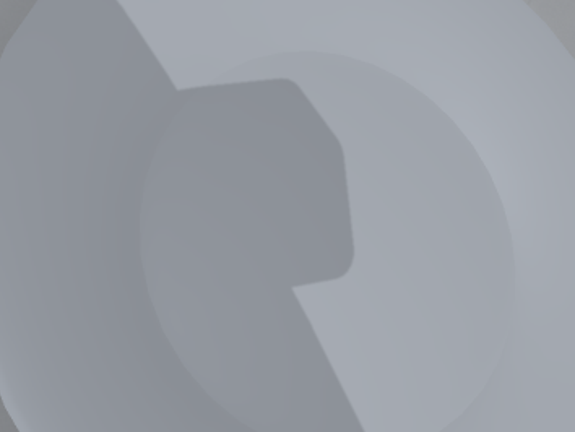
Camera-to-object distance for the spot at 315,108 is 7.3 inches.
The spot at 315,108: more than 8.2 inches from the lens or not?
Nope
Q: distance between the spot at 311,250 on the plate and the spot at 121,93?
2.2 inches
